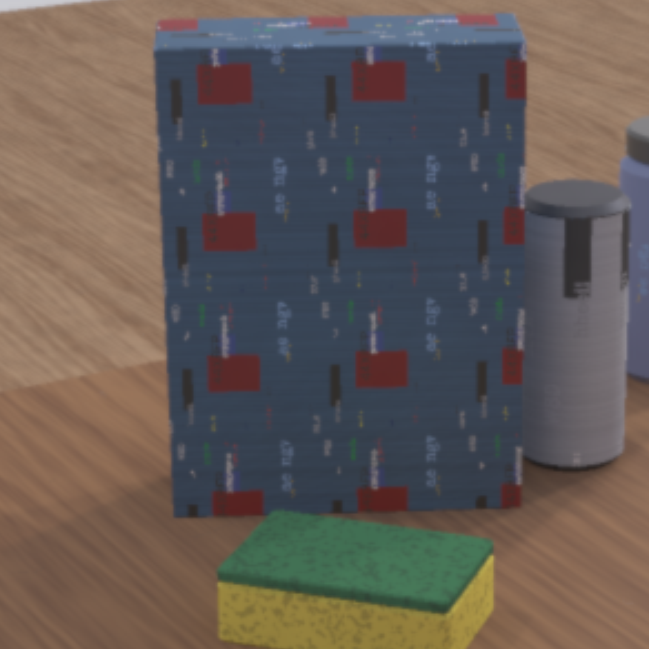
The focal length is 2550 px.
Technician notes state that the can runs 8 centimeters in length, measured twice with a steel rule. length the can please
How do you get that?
Actual size = 8.0 cm (from the question)
There's nothing to calculate: the length is 8.0 cm.
